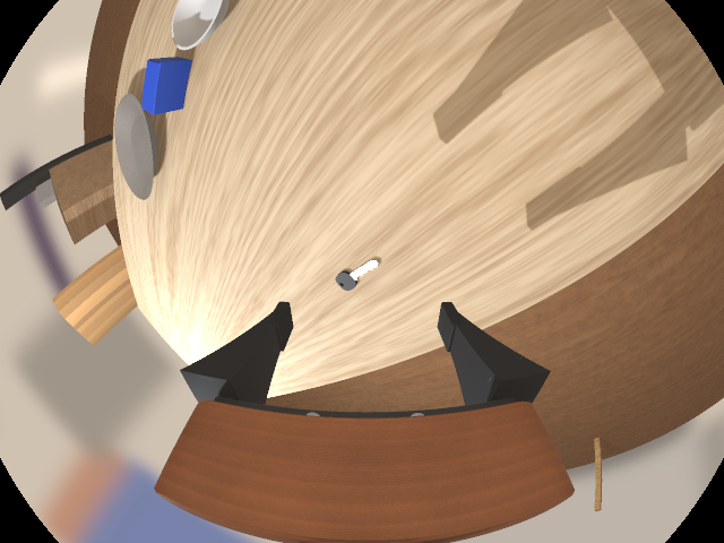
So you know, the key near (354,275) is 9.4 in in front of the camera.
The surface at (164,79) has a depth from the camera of 5.9 in.
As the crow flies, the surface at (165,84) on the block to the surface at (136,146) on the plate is 7.9 in.
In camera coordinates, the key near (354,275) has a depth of 9.4 in.
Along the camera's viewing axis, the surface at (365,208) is 7.8 in out.
